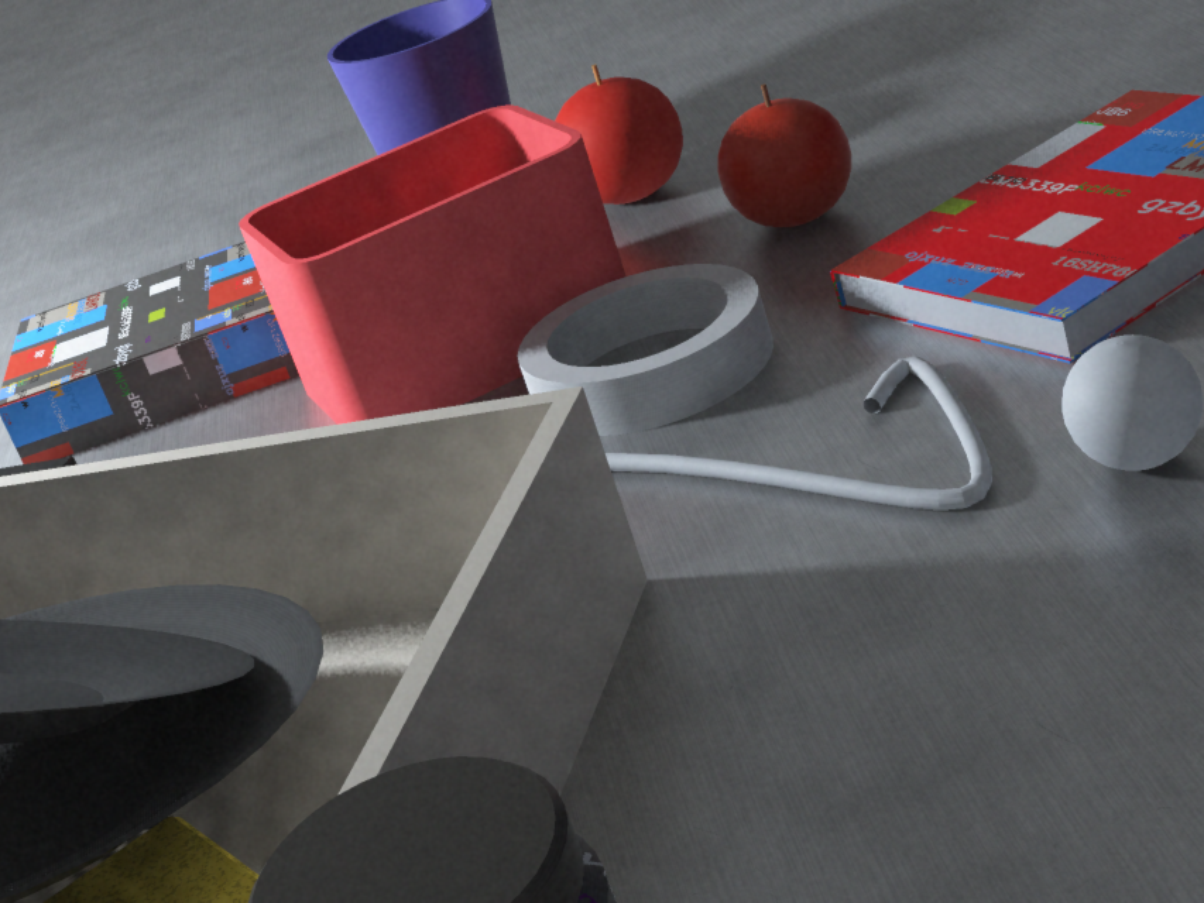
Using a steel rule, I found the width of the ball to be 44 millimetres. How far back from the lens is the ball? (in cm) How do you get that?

Actual size ≈ 4.4 cm (from the question)
Endpoints: (1070, 433), (1195, 371)
Size in pixels = √((1195 - 1070)² + (433 - 371)²) = 140 px
Focal length ≈ 1980 px
Distance = focal length · actual size / size in pixels = 1980 · 4.4 / 140 = 62.2 cm
